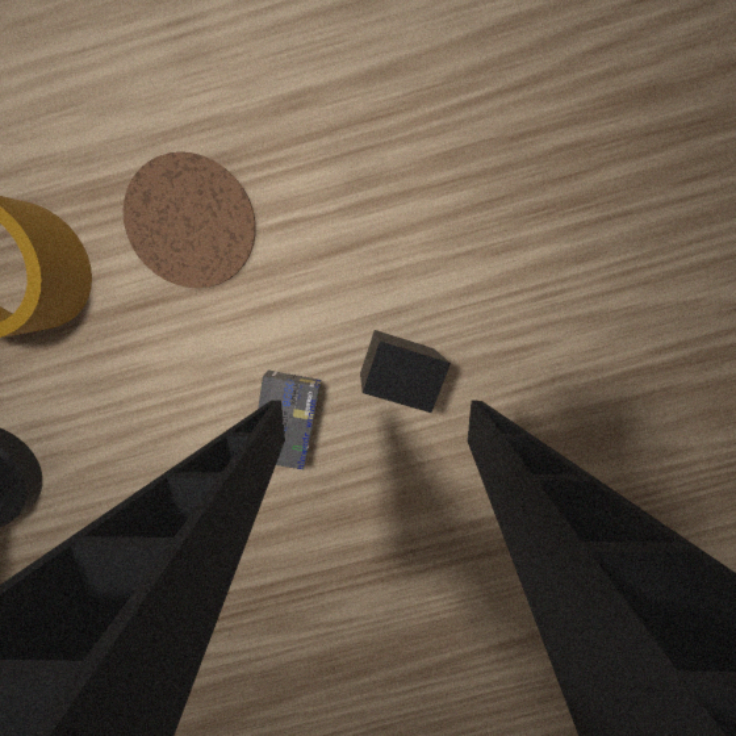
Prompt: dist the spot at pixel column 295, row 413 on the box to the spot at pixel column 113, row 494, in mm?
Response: I'd say 184 mm.

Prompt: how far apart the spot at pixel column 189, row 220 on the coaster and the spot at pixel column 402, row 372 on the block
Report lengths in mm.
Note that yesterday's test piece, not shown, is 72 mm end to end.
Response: 190 mm or so.

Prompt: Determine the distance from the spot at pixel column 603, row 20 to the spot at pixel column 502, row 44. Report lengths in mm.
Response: It's about 71 mm.

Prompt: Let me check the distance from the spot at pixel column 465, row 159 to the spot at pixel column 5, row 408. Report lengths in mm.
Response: Straight line: 410 mm.

